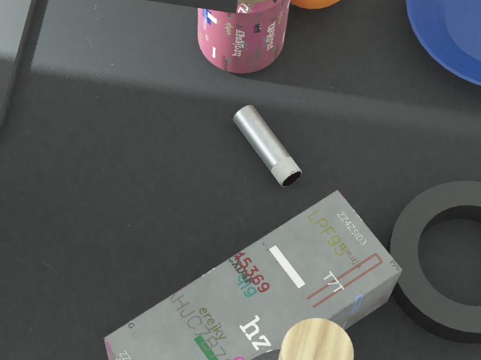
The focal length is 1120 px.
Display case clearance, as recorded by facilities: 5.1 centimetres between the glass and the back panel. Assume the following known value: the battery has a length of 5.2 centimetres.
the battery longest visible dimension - 5.2 centimetres
